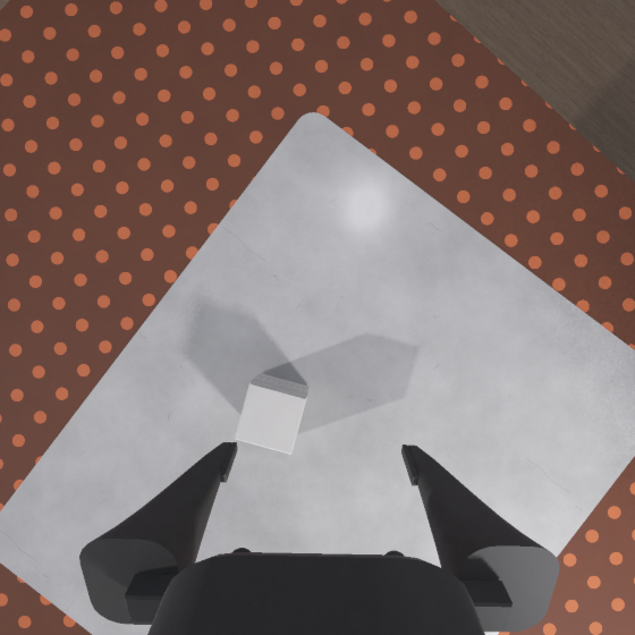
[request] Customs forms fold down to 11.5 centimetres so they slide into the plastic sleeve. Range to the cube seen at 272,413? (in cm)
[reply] Somewhere near 23.2 centimetres.
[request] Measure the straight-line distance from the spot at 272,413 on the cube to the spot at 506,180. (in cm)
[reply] That's roughly 25.3 centimetres.
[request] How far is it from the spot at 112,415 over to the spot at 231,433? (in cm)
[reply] It comes to 9.7 centimetres.
